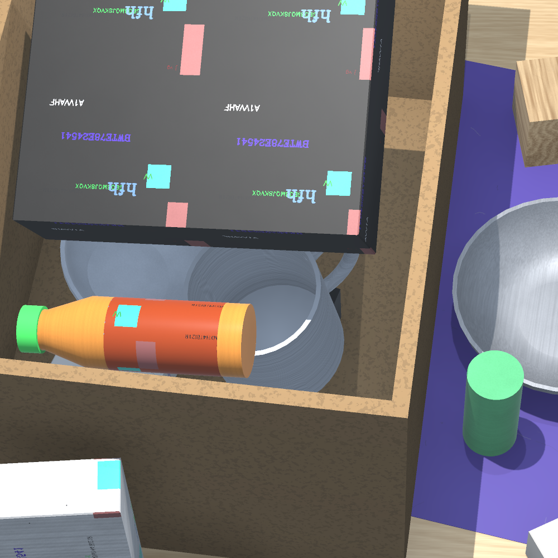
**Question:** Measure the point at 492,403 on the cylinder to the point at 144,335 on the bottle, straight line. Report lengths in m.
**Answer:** The distance is about 0.24 meters.

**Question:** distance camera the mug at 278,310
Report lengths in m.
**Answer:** Close to 1.4 meters.

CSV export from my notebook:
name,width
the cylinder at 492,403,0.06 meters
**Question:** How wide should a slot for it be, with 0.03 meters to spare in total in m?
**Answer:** That would be 0.09 meters.

